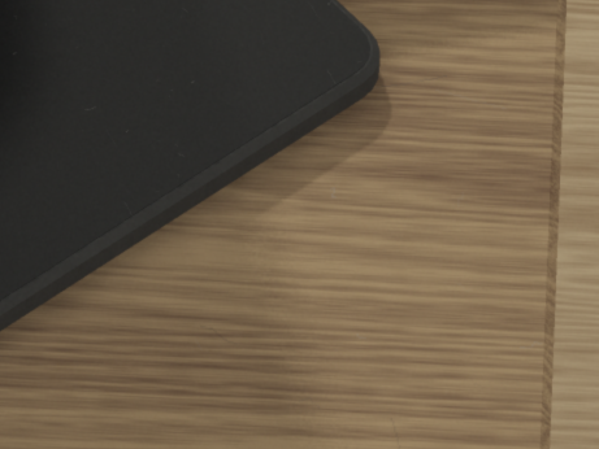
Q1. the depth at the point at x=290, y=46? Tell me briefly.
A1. The point at x=290, y=46 has a depth from the camera of 1.3 metres.

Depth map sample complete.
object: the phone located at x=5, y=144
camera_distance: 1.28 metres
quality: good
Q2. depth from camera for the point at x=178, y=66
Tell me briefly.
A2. The range from the camera to the point at x=178, y=66 is 1.29 metres.

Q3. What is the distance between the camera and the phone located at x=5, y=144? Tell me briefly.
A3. The depth of the phone located at x=5, y=144 is 1.28 metres.

